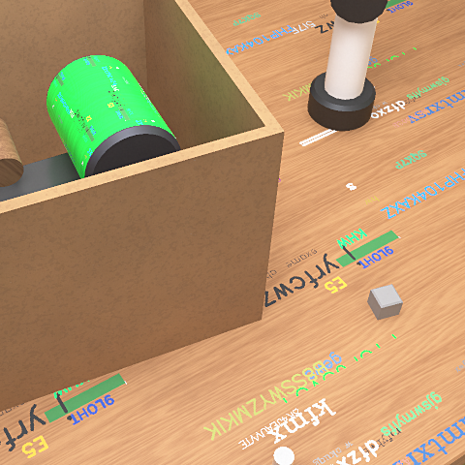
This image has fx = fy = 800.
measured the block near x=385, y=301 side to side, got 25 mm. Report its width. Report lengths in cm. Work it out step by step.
Actual size = 2.5 cm (given)
No estimate is needed, so the answer is 2.5 cm.
